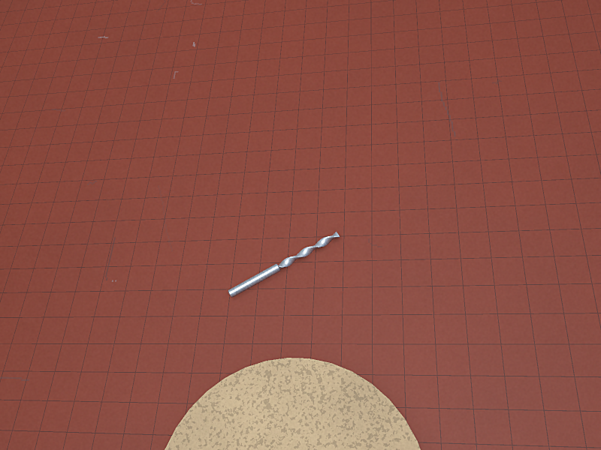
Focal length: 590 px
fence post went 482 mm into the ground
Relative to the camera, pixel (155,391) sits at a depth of 234 mm.
